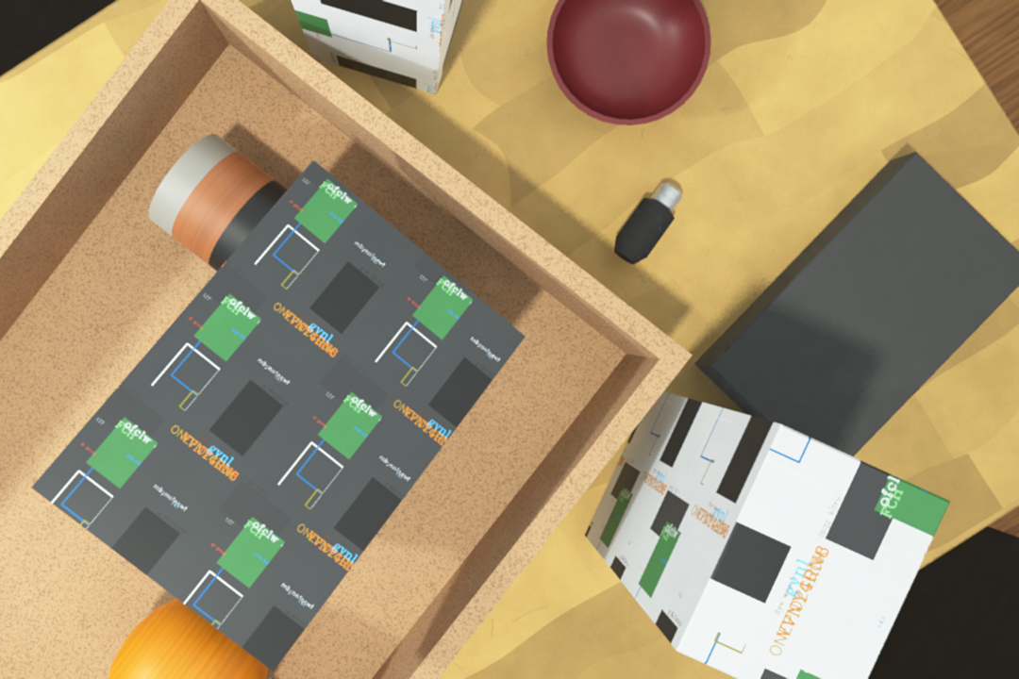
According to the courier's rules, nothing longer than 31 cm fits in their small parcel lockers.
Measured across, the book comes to 13 cm.
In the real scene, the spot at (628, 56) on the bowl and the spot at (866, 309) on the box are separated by 19 cm, point to point.
